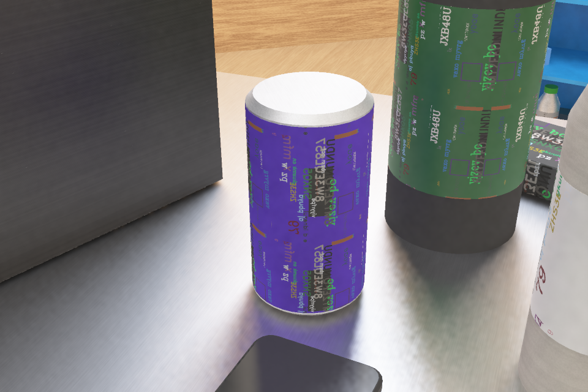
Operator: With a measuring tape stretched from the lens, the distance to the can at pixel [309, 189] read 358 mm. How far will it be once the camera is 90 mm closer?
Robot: It works out to 268 mm.
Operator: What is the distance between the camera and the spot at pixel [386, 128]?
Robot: The camera is 620 mm from the spot at pixel [386, 128].
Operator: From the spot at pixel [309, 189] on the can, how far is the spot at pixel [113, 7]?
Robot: 167 mm
